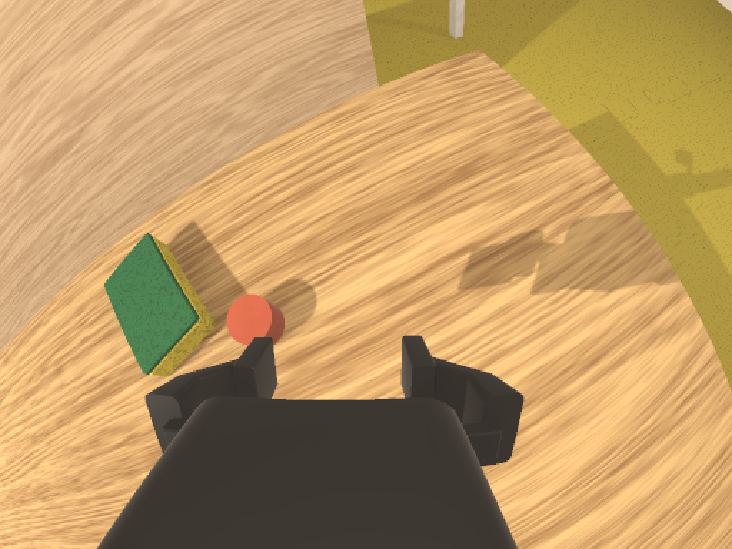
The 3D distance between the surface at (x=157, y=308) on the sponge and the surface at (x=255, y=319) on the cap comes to 0.087 meters.
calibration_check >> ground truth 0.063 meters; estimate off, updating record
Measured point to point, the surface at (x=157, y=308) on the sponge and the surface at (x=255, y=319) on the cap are 0.063 meters apart.
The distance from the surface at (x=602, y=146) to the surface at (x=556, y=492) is 0.884 meters.
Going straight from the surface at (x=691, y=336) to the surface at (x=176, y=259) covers 0.327 meters.
